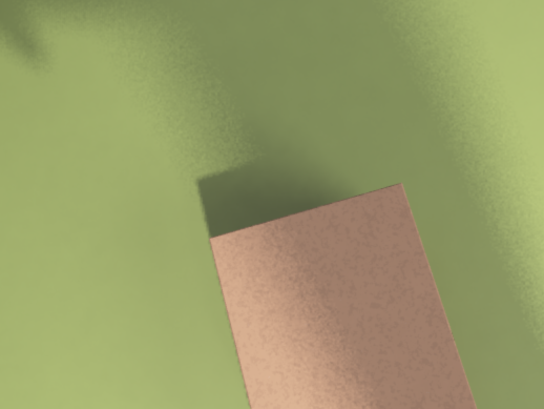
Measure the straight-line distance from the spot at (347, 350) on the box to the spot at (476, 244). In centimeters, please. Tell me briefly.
That's roughly 14.7 centimetres.
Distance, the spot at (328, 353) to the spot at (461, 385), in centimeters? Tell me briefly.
Around 7.3 centimetres.
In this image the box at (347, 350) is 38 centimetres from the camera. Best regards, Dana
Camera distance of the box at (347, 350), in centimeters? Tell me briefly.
Using the given value, 38 centimetres.
